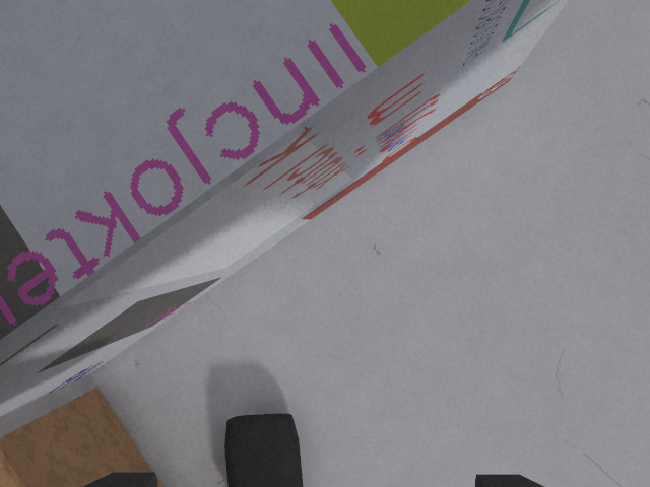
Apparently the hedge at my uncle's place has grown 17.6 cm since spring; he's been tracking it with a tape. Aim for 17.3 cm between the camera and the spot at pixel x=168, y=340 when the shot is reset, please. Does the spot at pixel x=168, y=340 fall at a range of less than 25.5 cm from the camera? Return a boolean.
True

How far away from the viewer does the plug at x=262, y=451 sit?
16.3 cm.

